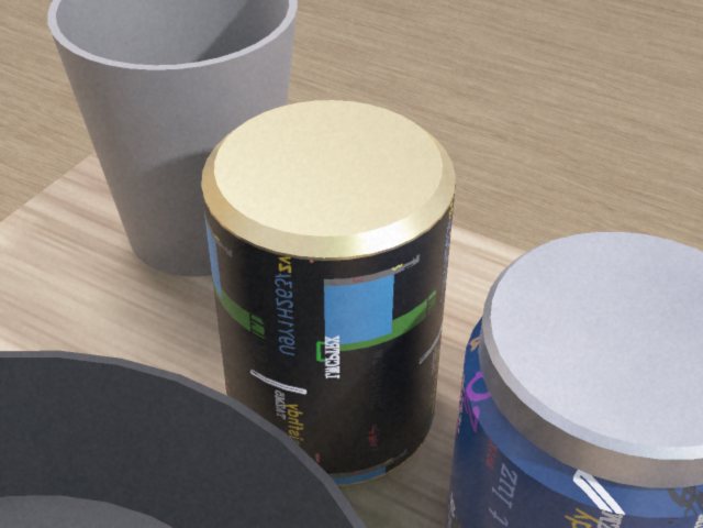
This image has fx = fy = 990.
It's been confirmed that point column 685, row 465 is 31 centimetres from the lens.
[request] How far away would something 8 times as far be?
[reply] 248 centimetres.
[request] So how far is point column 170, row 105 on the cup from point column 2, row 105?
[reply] 193.7 centimetres.
